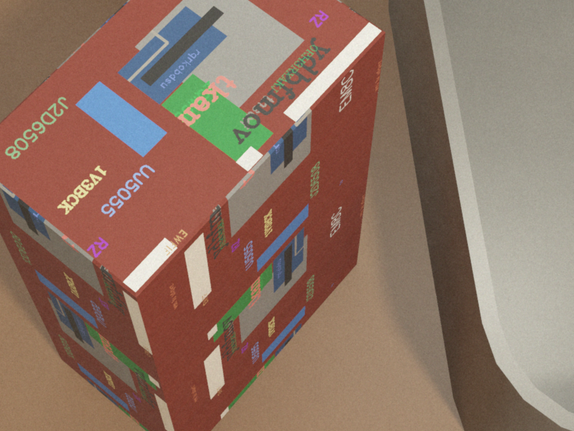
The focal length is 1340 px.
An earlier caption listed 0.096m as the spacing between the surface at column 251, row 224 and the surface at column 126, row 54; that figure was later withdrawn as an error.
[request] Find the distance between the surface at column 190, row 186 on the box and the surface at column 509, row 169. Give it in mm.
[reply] Around 210 mm, point to point.
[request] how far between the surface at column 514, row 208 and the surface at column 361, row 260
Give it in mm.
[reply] 61 mm or so.
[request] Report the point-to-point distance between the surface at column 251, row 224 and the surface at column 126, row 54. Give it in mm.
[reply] Somewhere around 56 mm.
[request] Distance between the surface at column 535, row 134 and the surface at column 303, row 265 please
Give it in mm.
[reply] The distance is about 132 mm.
